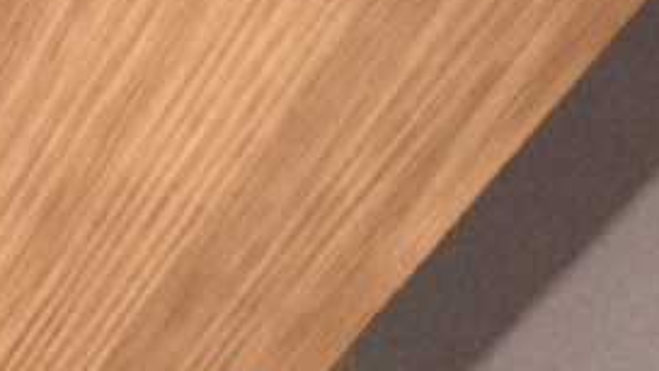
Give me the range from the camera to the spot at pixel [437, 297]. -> 109.6 cm
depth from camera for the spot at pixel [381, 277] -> 43.2 cm
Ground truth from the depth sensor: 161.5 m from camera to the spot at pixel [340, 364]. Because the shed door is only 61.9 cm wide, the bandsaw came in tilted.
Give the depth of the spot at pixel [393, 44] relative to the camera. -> 37.9 cm
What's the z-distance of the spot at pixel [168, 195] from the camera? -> 42.2 cm
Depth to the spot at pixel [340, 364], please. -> About 161.5 cm, going by the photo. Is 161.5 m a typo?
